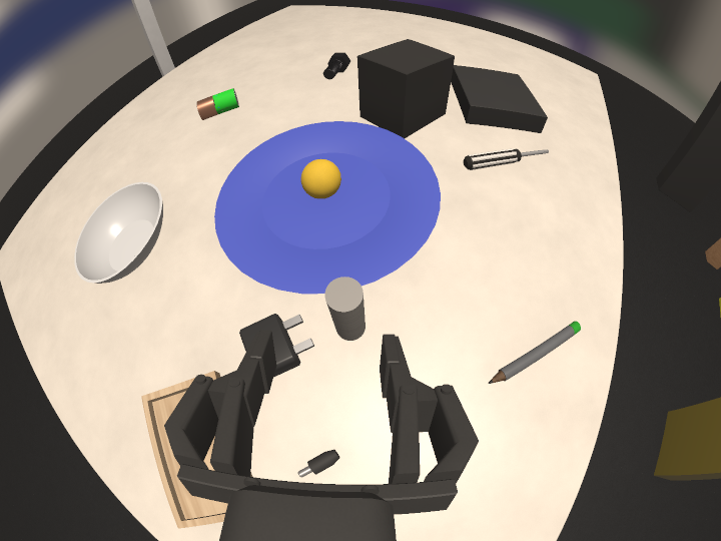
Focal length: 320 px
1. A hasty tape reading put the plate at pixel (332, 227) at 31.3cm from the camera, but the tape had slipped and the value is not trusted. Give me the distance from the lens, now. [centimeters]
29.6 centimeters
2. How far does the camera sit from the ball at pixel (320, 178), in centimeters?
28.1 centimeters
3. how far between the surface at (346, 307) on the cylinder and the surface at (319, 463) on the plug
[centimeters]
11.4 centimeters
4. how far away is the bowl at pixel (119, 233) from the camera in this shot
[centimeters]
30.9 centimeters
